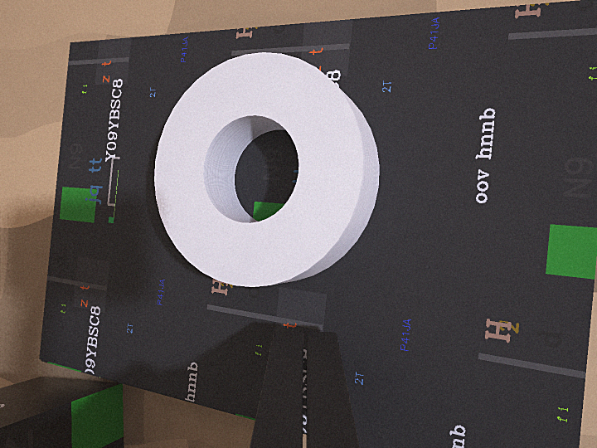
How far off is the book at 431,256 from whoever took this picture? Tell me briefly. Estimated at 13.9 centimeters.
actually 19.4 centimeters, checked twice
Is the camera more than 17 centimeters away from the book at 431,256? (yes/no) yes
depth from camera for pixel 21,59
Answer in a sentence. The camera is 31.2 centimeters from pixel 21,59.
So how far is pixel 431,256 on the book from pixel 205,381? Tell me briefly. 12.4 centimeters
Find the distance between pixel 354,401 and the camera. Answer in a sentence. That's 20.4 centimeters.
